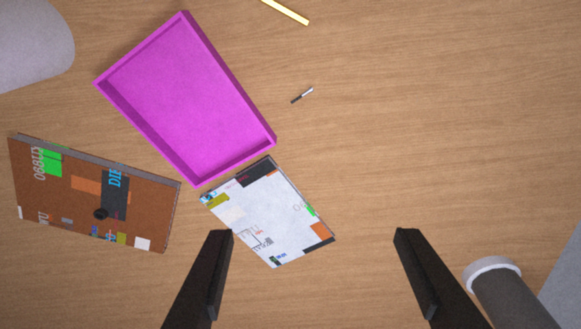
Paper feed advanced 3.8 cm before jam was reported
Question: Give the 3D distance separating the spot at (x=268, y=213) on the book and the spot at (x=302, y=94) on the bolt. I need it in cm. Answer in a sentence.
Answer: The distance from the spot at (x=268, y=213) on the book to the spot at (x=302, y=94) on the bolt is 18.6 cm.

